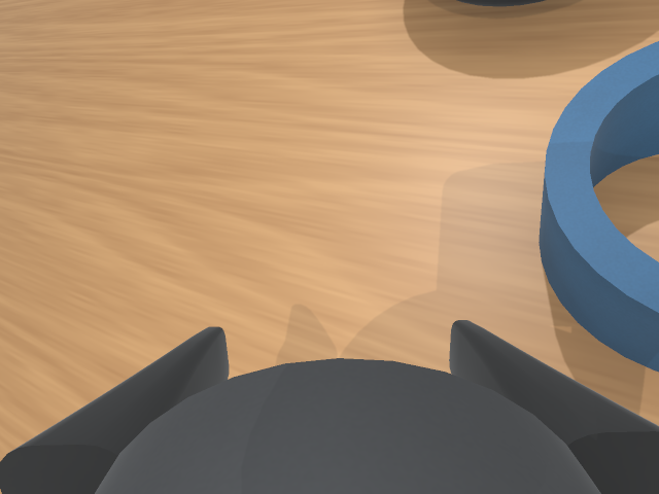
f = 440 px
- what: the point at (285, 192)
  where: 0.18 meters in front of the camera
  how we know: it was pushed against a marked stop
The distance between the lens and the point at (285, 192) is 0.18 meters.
